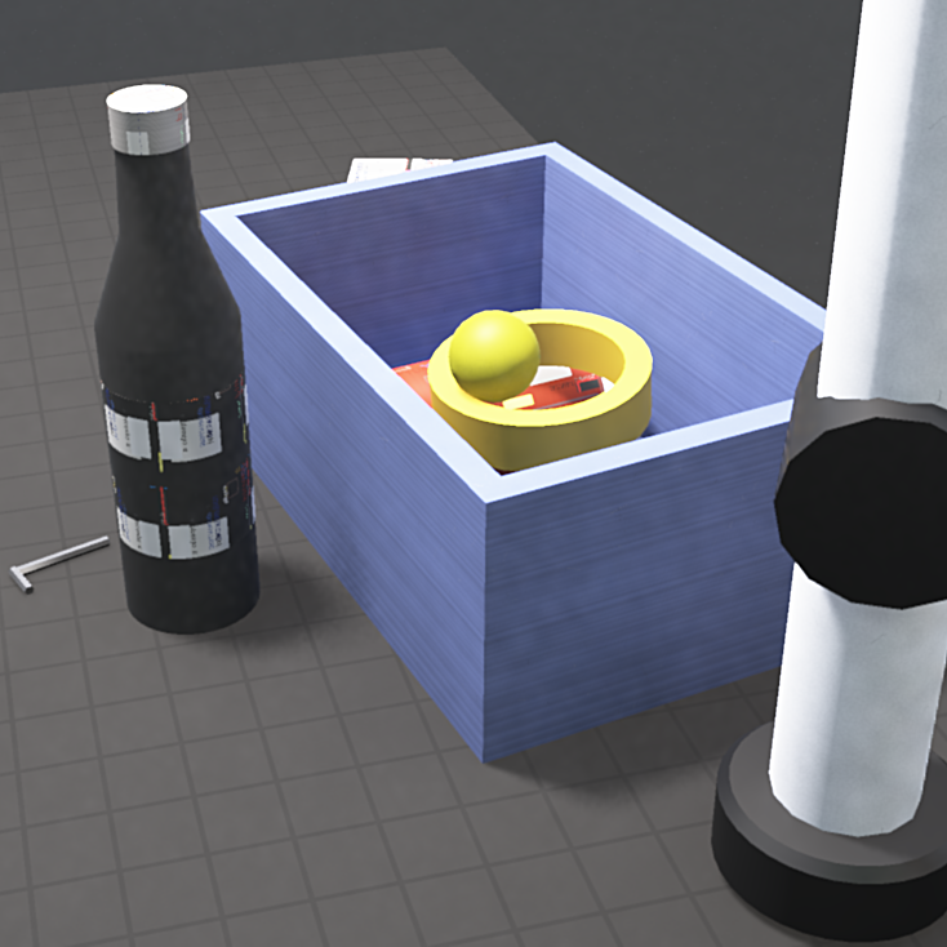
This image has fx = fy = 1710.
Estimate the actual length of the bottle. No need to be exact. 0.23 metres
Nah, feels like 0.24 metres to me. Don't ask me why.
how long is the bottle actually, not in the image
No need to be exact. 0.23 metres
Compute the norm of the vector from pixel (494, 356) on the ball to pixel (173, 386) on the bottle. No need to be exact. 0.14 metres
